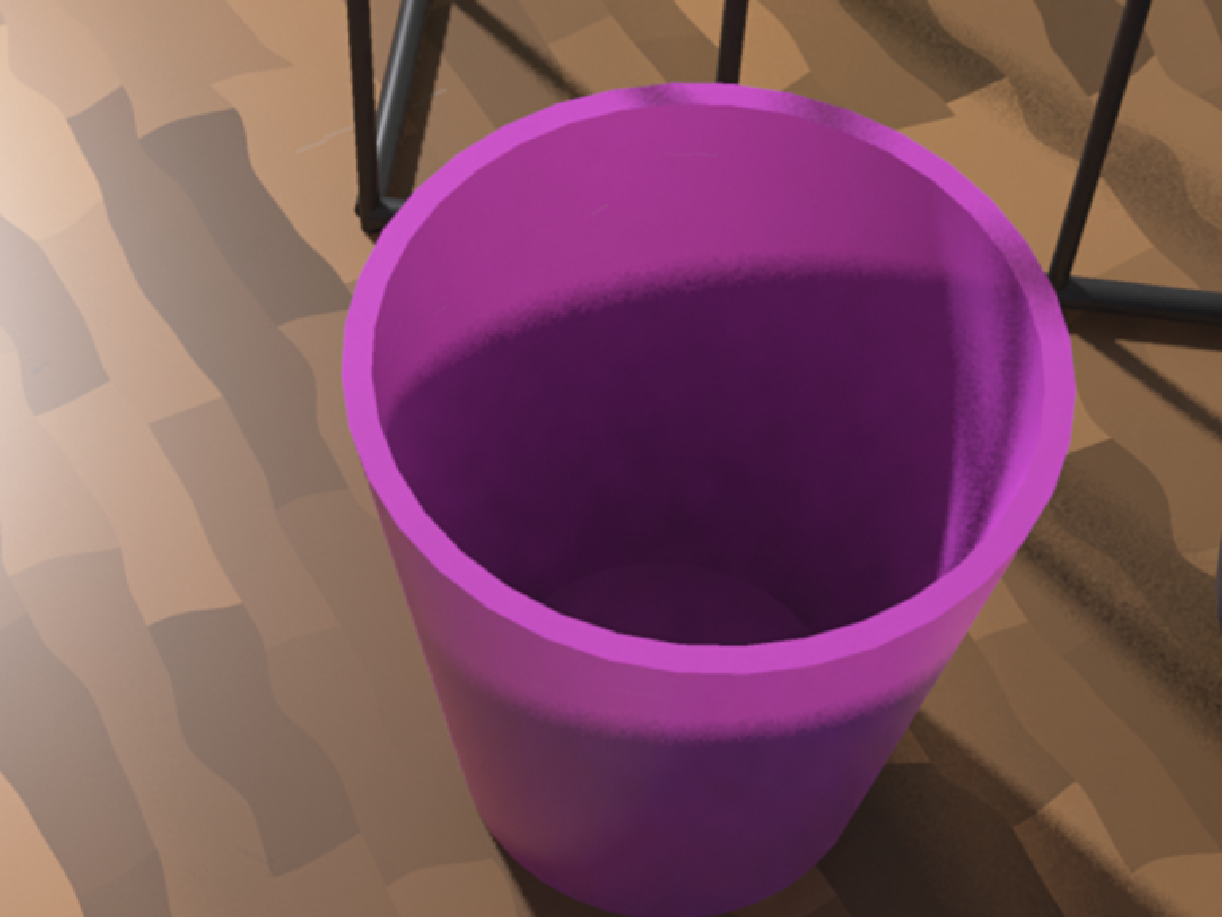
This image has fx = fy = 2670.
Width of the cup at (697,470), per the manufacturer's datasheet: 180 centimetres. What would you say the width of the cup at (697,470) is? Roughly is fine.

Roughly 7 centimetres. The 180 centimetres figure must have the wrong number or unit.

